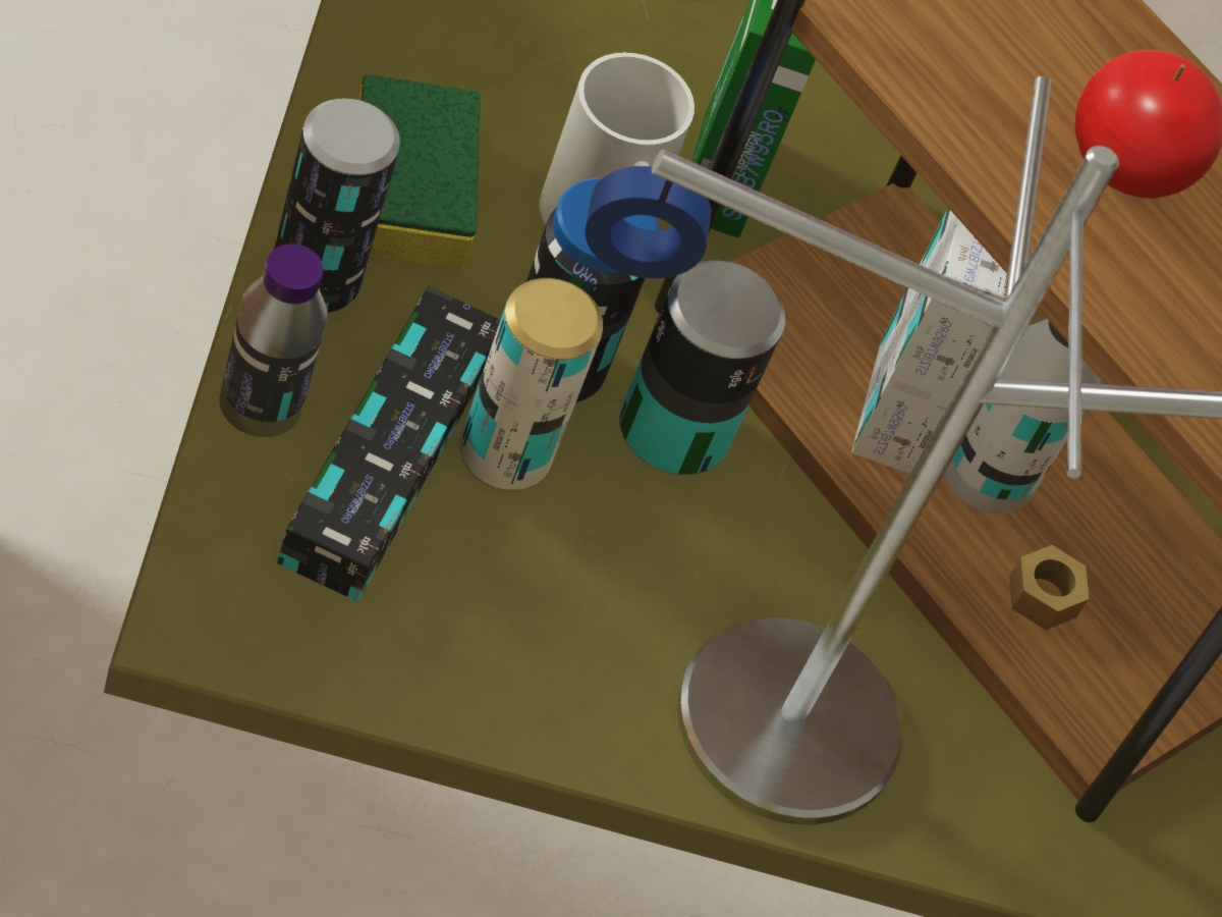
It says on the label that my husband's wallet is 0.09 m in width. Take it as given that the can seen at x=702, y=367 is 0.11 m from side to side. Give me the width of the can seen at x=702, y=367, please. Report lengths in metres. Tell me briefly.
It's 0.11 m, as stated.
